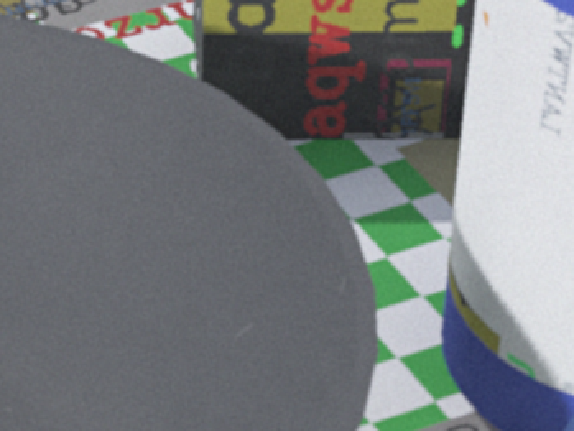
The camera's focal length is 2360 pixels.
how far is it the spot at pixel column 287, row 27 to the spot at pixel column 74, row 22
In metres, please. 0.065 metres
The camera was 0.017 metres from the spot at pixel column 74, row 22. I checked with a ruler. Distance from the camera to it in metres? Roughly 0.491 metres. The 0.017 metres figure must have the wrong number or unit.
